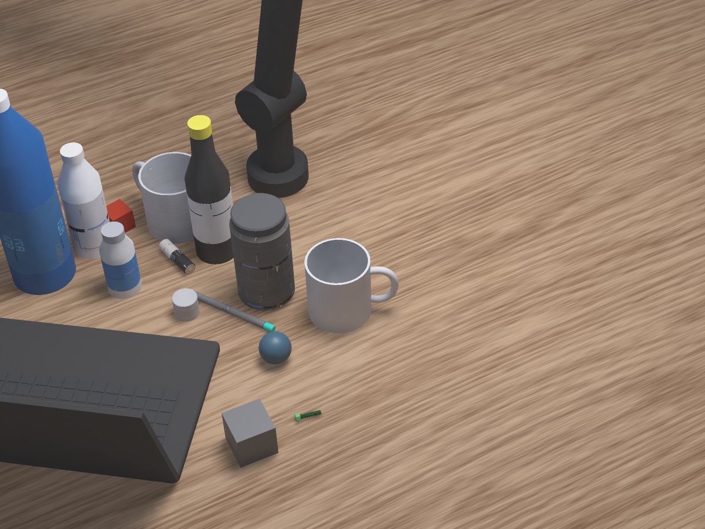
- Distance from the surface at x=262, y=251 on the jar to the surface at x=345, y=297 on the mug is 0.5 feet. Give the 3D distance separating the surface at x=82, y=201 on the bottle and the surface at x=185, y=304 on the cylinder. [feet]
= 0.8
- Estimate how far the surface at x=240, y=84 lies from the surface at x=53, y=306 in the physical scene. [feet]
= 2.2
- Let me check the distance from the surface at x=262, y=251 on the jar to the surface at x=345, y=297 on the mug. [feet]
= 0.5
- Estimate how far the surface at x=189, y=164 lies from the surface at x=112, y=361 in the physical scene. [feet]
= 1.1
